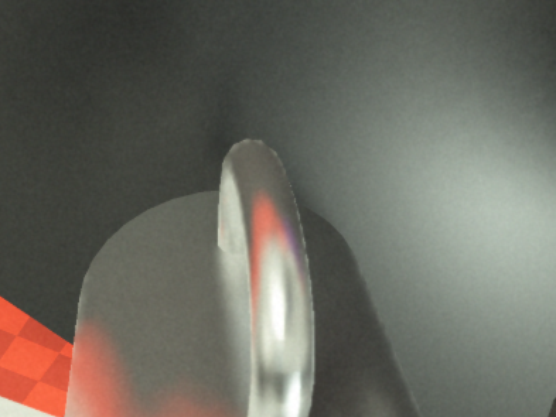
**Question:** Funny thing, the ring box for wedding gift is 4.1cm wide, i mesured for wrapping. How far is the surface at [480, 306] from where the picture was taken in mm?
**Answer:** It's 227 millimetres away.

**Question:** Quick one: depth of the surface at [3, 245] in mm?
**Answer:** Estimated at 188 millimetres.

